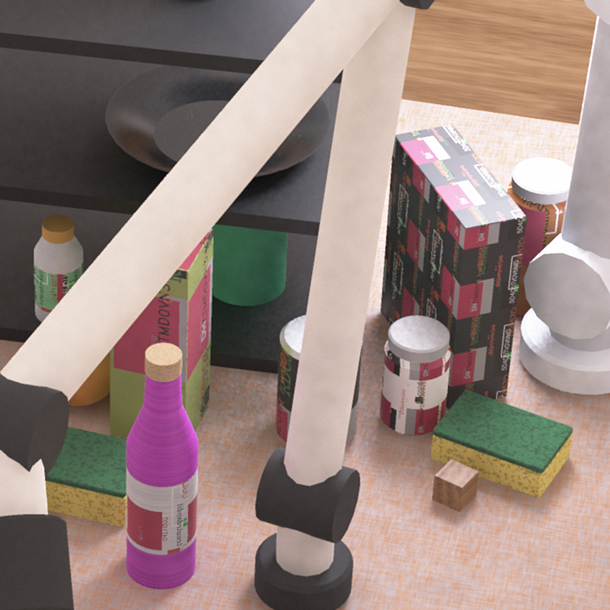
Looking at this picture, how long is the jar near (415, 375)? It's 0.11 m long.
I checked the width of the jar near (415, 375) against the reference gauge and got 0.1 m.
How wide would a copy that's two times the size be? Going by the figure you gave, it's 0.2 m.
